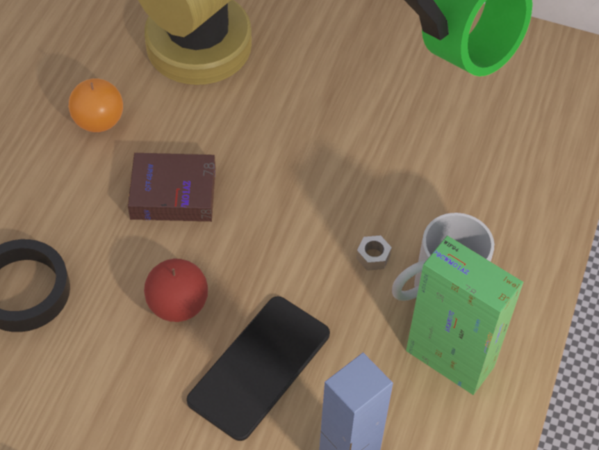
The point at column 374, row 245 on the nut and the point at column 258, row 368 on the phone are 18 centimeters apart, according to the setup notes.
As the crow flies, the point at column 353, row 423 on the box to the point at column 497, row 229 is 36.5 centimeters.
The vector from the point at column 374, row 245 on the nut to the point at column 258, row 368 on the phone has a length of 18 centimeters.
